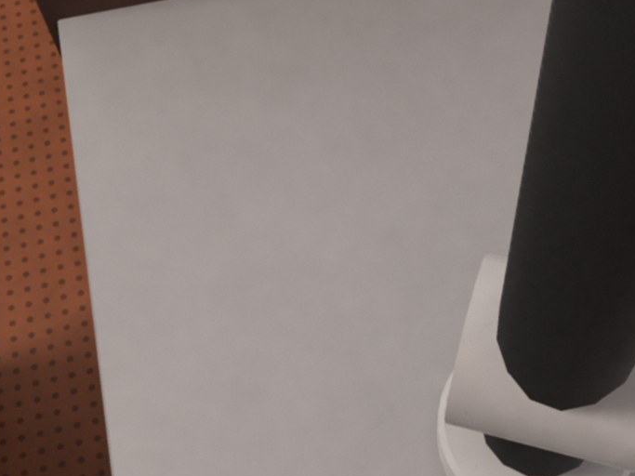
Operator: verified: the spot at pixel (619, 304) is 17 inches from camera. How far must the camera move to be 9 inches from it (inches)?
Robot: 8 inches
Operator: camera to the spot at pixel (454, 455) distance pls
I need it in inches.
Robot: roughly 27.4 inches
